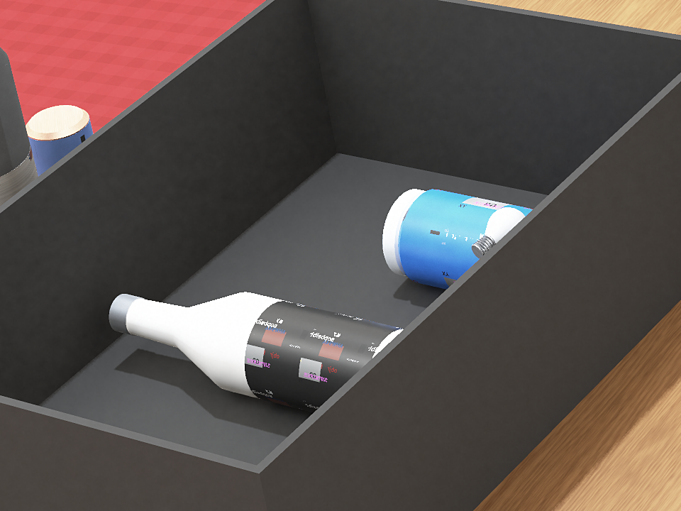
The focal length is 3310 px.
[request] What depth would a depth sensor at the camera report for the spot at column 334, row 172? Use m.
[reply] about 2.8 m
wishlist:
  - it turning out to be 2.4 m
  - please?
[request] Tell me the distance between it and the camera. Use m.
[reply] about 2.8 m
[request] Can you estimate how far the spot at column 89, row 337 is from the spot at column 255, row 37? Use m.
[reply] about 0.3 m
